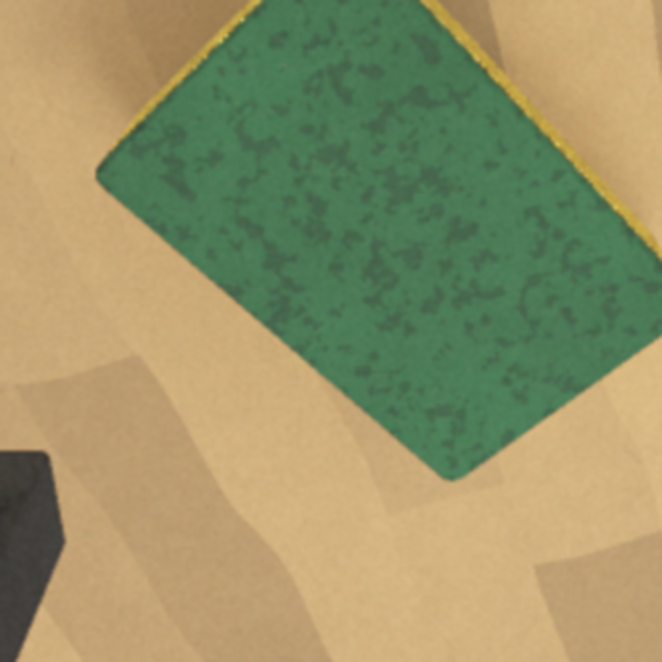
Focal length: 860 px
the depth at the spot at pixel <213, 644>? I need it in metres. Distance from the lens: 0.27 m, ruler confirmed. Based on your figure, 0.27 m.
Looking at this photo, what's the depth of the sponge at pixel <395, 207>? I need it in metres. 0.158 m.
